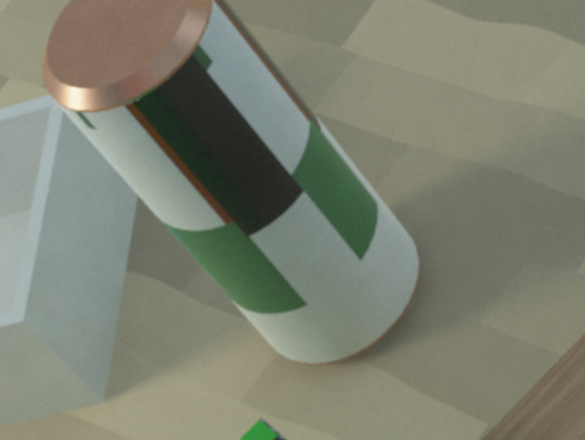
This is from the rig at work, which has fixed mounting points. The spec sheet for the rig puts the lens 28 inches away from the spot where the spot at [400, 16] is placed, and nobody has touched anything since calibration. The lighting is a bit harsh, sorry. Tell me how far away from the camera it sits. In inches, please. 28
